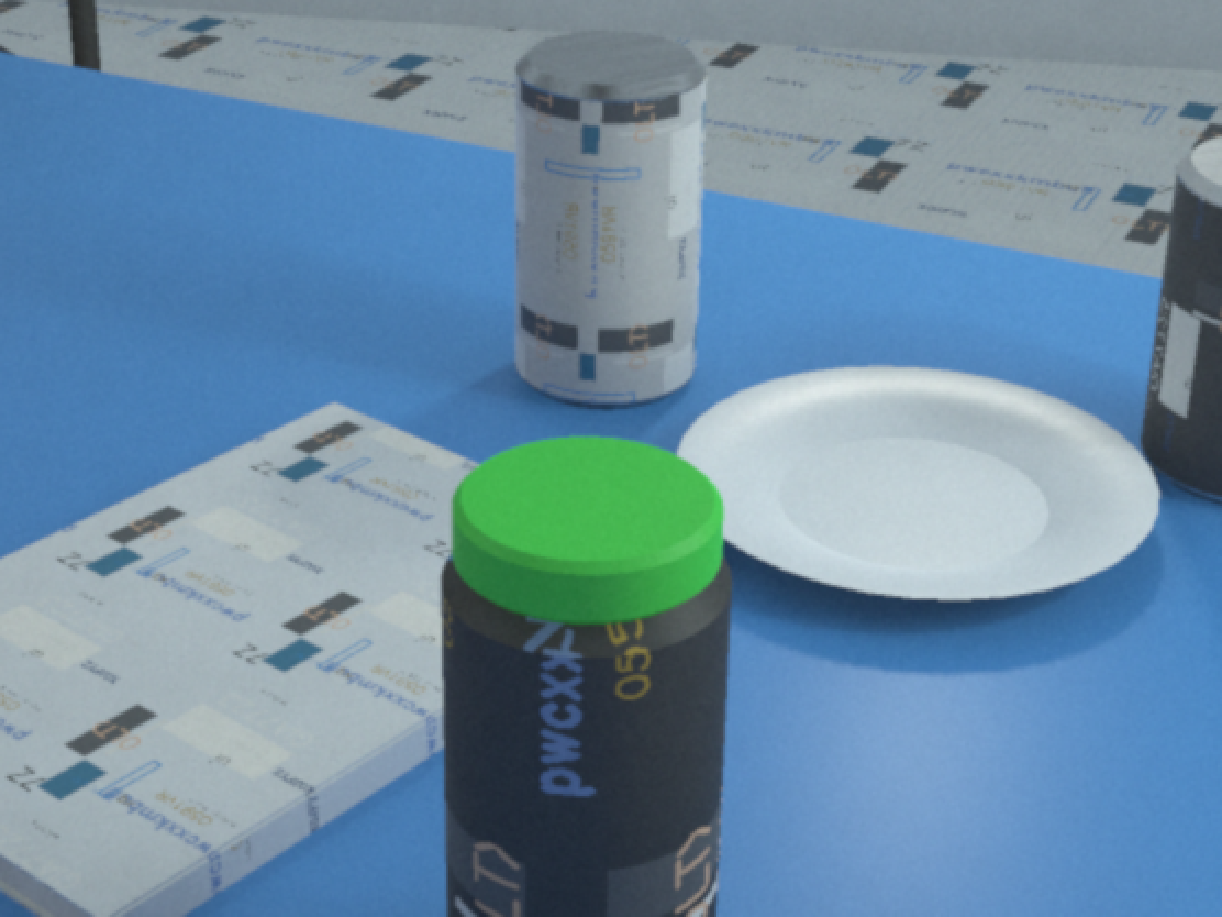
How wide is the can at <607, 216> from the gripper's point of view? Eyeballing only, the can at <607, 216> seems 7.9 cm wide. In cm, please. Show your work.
Depth ≈ 81.0 cm
Opposite edges: (517, 219), (700, 219)
Span in pixels = 700 - 517 = 183 px
Focal length ≈ 2320 px
Actual span = depth · span in pixels / focal length = 81.0 · 183 / 2320 = 6.4 cm
